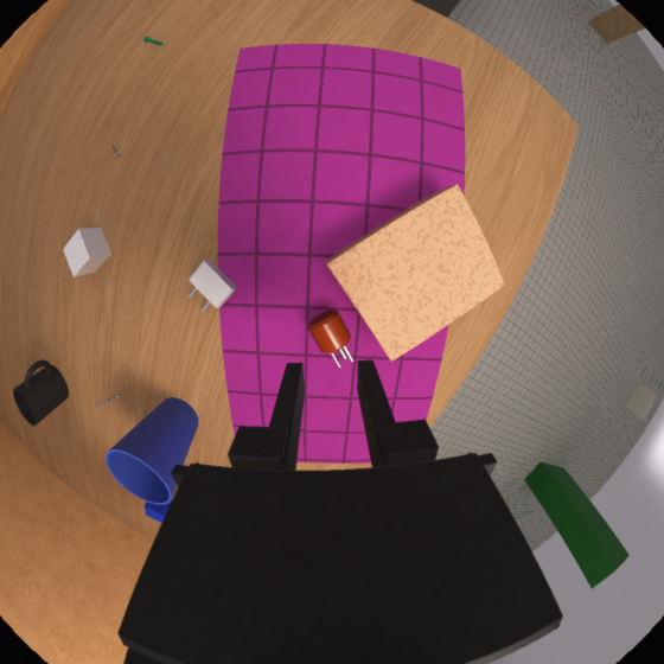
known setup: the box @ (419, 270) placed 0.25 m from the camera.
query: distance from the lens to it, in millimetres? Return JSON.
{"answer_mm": 250}
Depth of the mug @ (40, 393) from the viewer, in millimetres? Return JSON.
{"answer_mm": 275}
